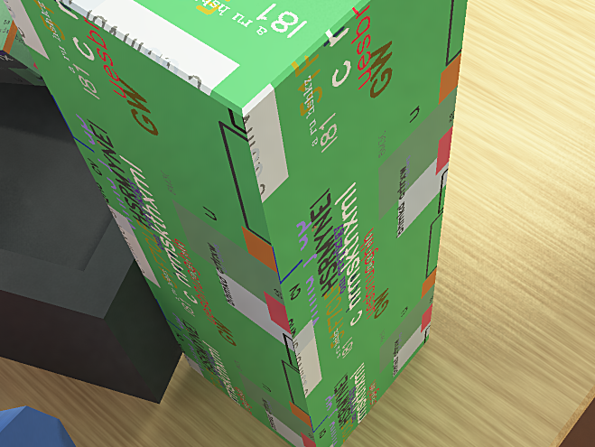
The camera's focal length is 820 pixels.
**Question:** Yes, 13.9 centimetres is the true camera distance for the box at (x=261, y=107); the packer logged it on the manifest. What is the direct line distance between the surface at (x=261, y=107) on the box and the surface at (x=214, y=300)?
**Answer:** 10.3 centimetres

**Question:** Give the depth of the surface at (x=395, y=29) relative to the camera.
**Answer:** 16.2 centimetres

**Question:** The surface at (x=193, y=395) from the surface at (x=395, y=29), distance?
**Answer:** 20.3 centimetres

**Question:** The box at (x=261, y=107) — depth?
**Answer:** 13.9 centimetres

